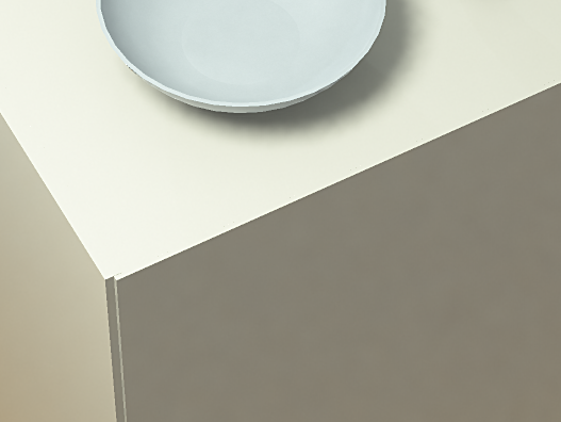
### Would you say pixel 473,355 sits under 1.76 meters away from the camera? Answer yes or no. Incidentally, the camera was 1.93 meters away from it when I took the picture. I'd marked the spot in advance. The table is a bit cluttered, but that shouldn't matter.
No.

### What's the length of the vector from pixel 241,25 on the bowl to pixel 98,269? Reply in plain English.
Taking depth into account, pixel 241,25 on the bowl and pixel 98,269 are 0.25 meters apart.

